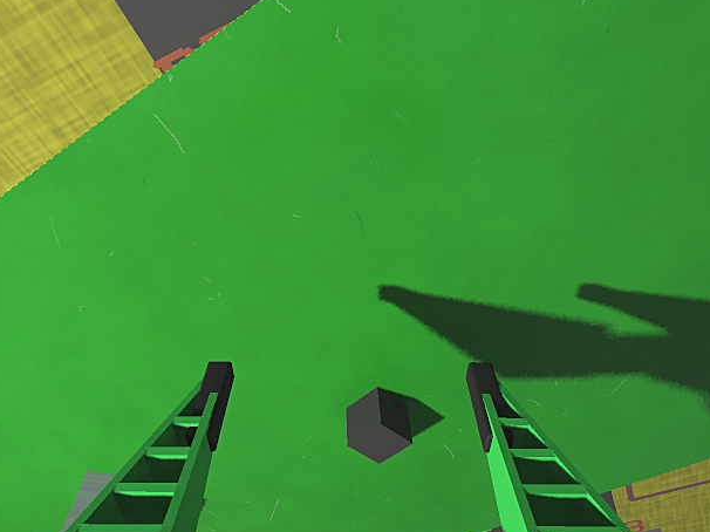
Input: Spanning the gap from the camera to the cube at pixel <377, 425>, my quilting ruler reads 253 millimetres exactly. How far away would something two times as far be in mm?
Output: That comes to 506 millimetres.
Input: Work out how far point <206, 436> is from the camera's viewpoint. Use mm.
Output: 138 millimetres from the camera.
